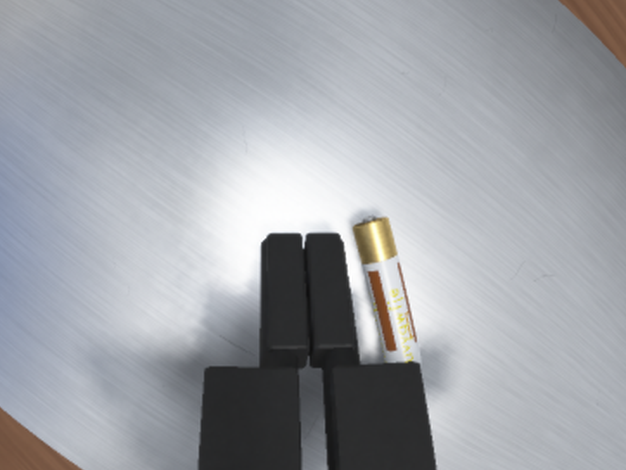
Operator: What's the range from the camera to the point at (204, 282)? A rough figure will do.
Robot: It's about 12 centimeters away.
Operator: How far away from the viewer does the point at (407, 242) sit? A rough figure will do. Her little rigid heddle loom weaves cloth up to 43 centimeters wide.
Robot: Approximately 13 centimeters.
